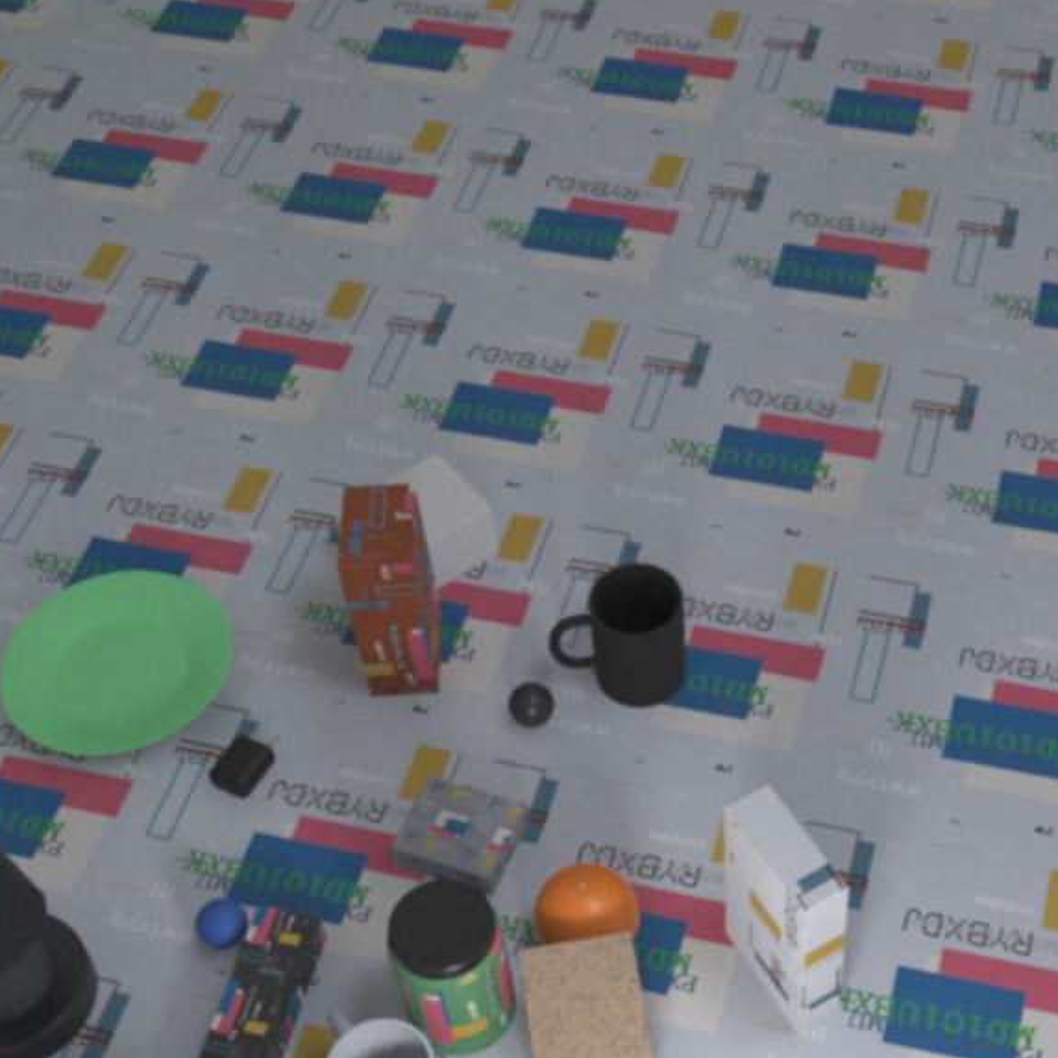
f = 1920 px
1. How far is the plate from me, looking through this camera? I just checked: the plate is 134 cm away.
That's 134 cm.
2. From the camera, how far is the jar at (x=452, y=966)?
The camera is 108 cm from the jar at (x=452, y=966).
